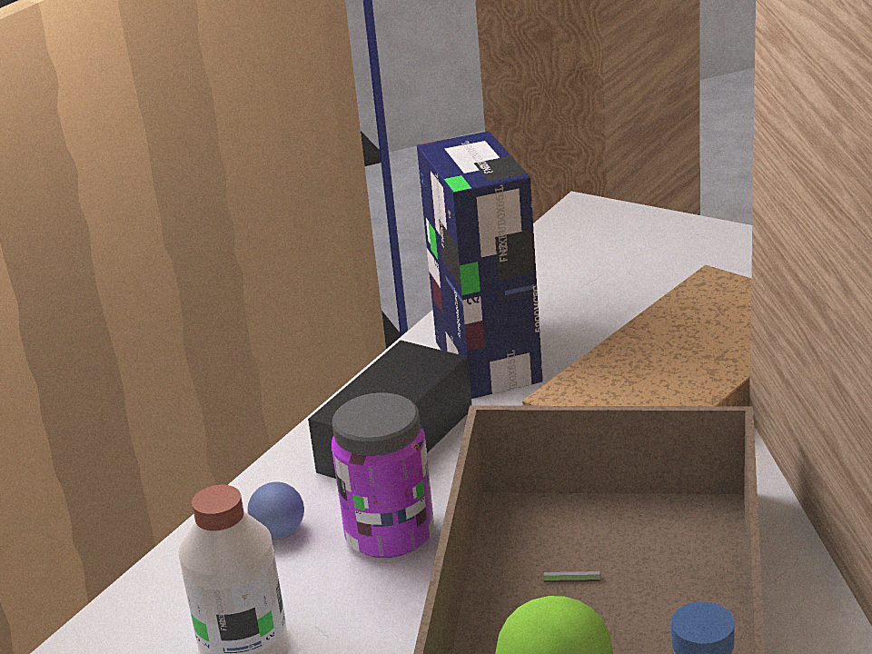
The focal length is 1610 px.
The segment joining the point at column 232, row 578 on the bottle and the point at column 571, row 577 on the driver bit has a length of 23 cm.
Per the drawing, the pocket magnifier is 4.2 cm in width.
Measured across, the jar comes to 6.3 cm.
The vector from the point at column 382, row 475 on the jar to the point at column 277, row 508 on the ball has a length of 9.4 cm.
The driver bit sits 108.1 cm from the camera.
